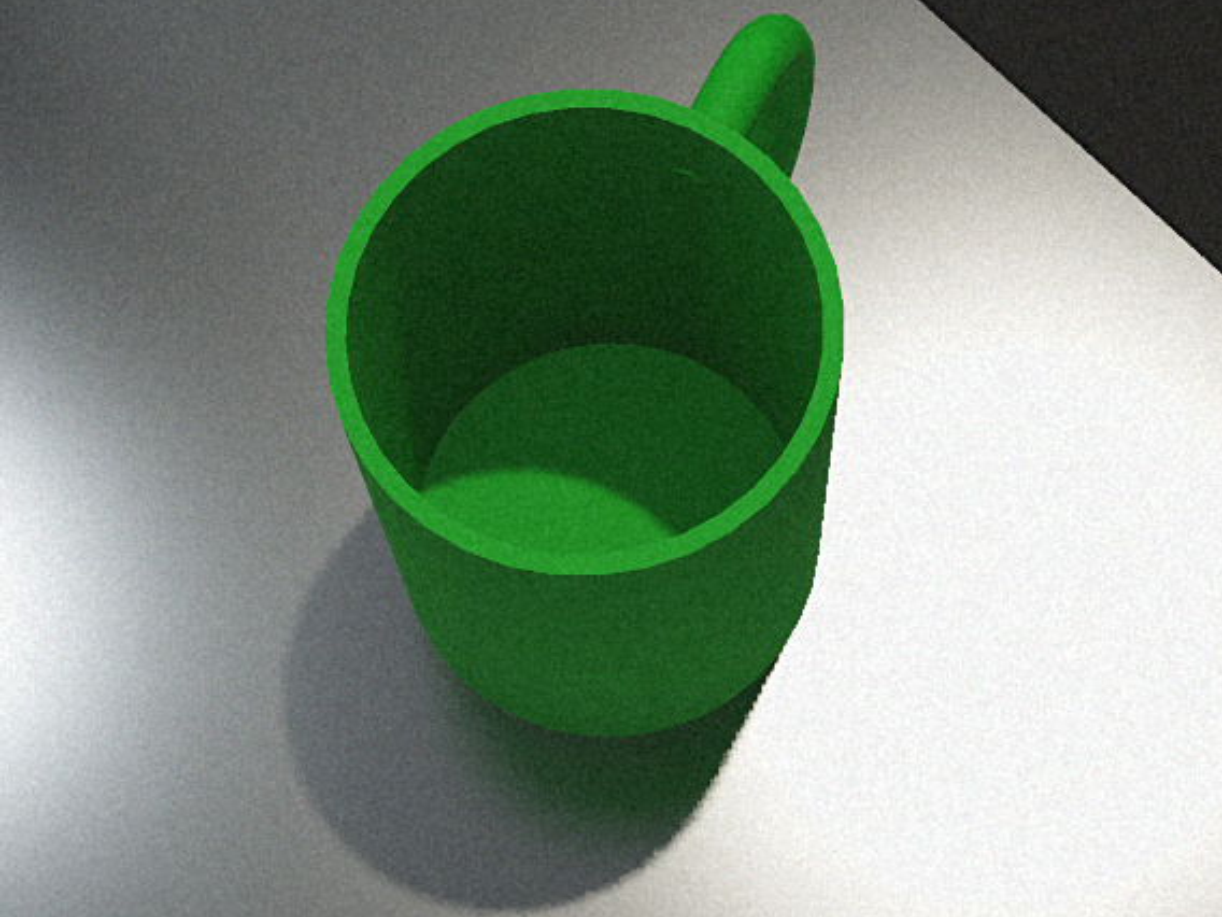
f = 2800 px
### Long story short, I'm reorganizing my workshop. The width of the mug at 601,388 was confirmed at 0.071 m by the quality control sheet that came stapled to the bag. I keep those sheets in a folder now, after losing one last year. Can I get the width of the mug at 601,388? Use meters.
0.071

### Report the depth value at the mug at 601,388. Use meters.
0.497

